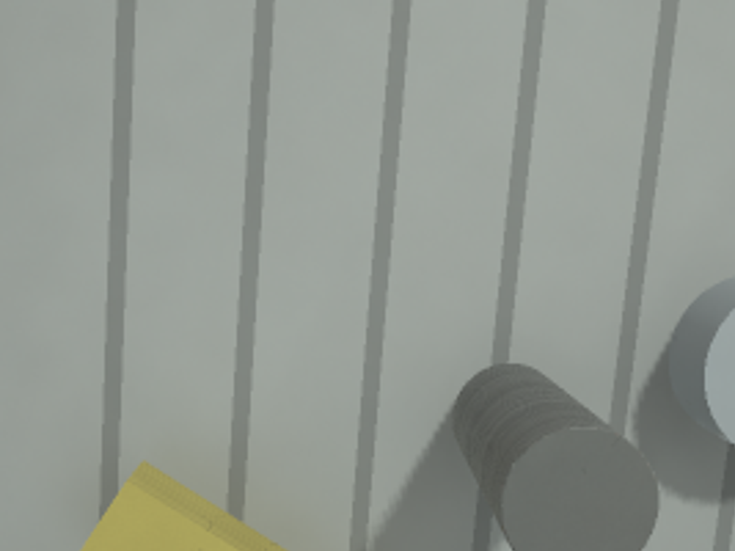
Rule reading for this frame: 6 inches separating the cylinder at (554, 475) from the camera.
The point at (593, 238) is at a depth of 9 inches.
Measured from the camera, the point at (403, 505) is 9 inches away.
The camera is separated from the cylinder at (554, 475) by 6 inches.
